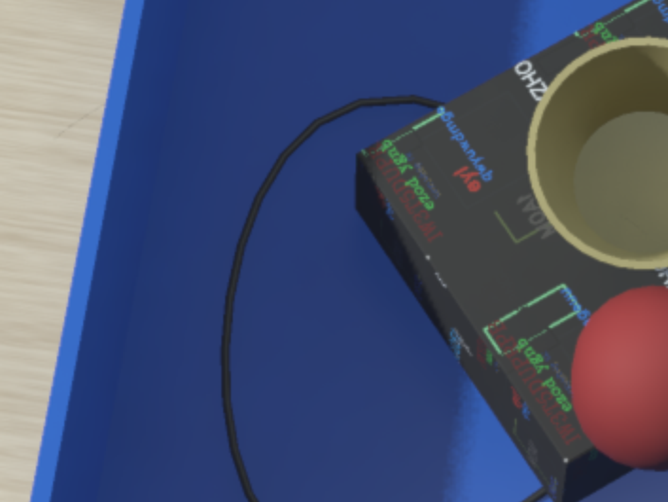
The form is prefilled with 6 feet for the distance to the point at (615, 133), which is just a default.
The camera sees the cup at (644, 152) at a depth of 6 feet.
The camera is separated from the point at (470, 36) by 7 feet.
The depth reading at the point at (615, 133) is 7 feet.
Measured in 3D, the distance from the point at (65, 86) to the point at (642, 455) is 1 foot.
